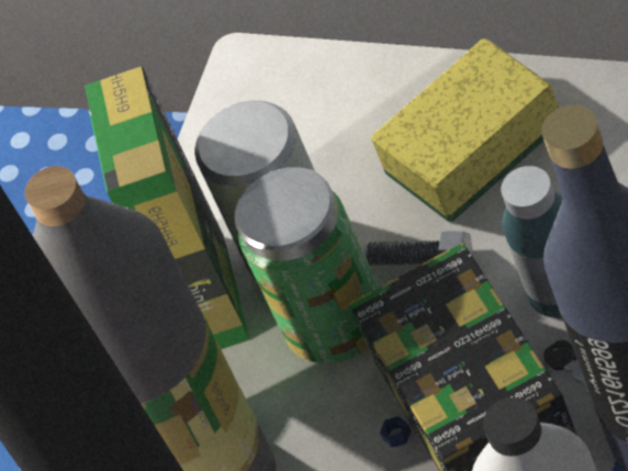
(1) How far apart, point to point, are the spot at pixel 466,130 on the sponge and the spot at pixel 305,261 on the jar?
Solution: 0.18 meters
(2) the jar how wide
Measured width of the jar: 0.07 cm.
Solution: About 0.07 meters, going by the photo. Is 0.07 cm a typo?
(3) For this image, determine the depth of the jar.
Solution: 2.04 meters
